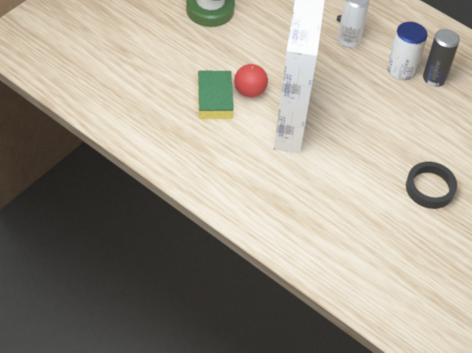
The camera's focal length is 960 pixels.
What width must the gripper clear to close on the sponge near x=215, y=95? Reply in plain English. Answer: Roughly 0.07 m.
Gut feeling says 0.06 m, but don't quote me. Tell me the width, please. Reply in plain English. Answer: 0.07 m or so.
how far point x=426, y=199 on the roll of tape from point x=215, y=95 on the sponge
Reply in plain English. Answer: Roughly 0.48 m in a straight line.
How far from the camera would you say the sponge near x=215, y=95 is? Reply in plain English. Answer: About 1.98 m.
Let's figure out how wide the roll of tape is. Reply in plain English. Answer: Close to 0.1 m.
